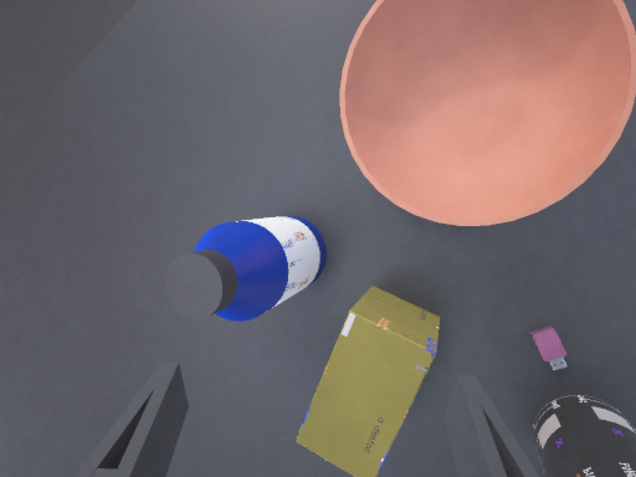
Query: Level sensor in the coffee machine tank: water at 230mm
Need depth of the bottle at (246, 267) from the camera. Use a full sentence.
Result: The camera is separated from the bottle at (246, 267) by 193mm.
